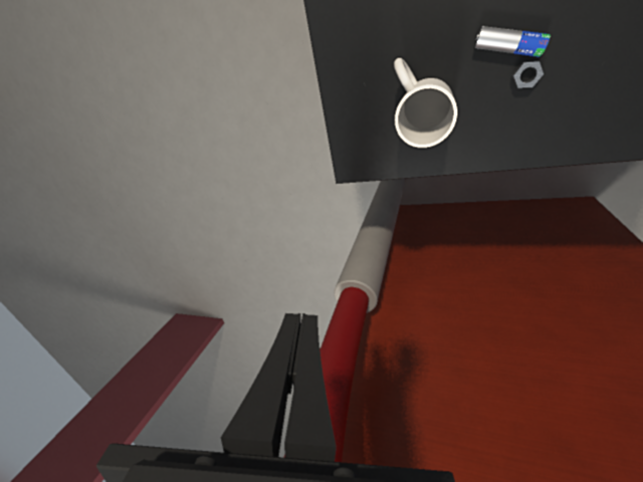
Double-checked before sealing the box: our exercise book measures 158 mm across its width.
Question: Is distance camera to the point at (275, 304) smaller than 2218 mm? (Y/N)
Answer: Y

